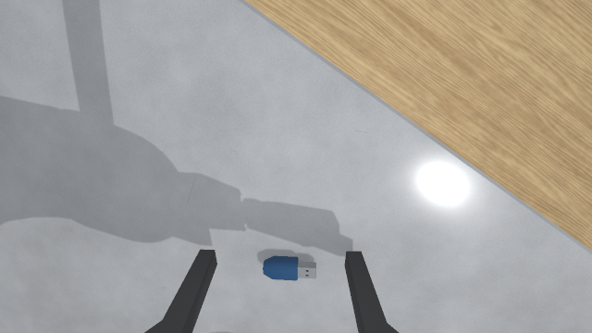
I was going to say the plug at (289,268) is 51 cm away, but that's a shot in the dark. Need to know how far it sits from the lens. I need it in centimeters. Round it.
16
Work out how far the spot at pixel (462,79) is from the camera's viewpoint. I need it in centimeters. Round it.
97
